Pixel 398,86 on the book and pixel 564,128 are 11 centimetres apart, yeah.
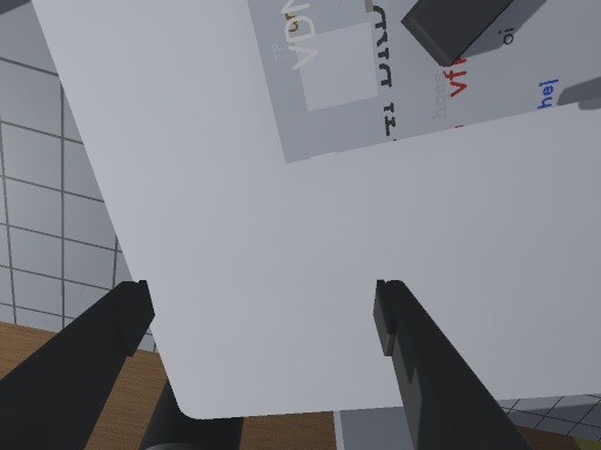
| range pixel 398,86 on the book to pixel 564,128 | 11 centimetres. |
